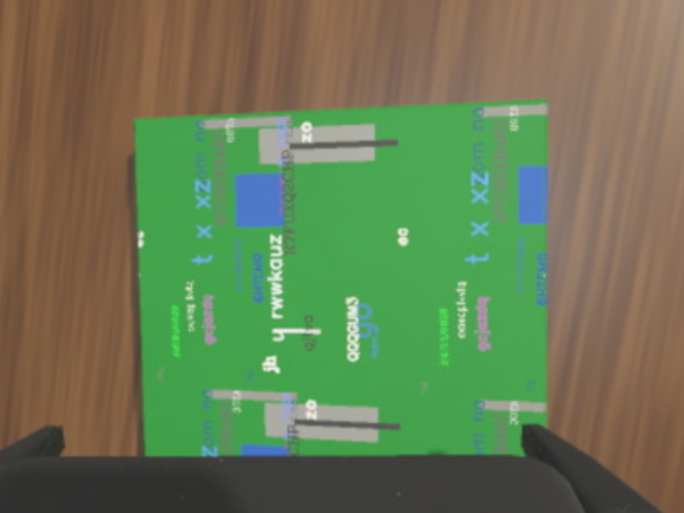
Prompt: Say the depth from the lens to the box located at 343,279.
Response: Roughly 22.1 cm from the viewpoint.

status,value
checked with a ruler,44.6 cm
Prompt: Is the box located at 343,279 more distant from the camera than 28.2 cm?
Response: Yes

